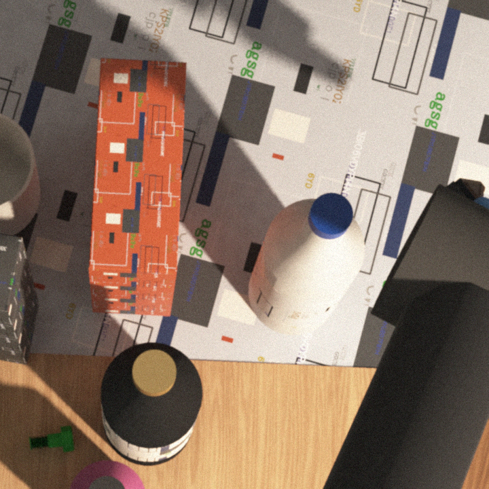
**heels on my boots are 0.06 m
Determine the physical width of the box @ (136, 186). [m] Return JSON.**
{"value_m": 0.07}

